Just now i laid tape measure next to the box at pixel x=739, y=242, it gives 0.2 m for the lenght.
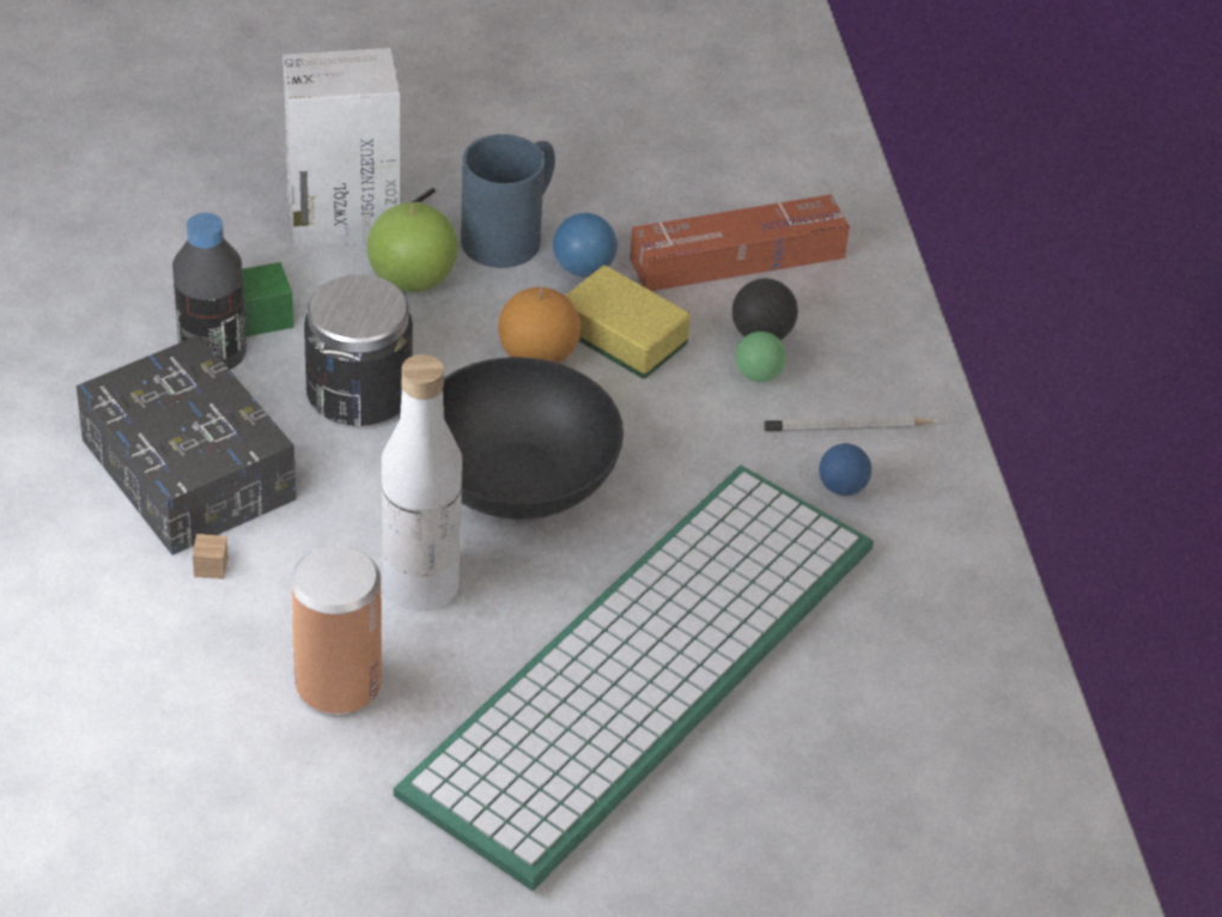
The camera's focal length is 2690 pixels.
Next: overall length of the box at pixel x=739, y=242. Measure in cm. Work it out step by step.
Physical size = 20.0 cm (given)
Answer: 20.0 cm
